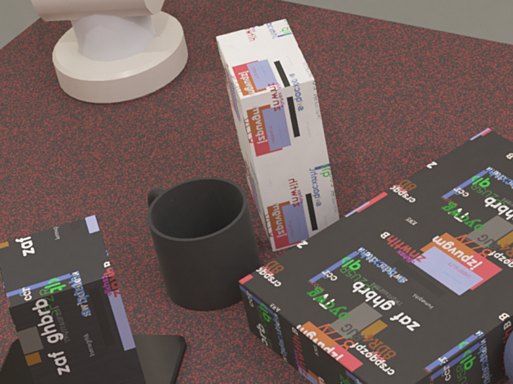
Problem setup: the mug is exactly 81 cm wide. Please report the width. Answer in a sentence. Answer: I think there's been a mix-up: it looks like 81 mm, not 81 cm.
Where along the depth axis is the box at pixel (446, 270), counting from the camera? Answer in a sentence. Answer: I'd say 1200 mm.
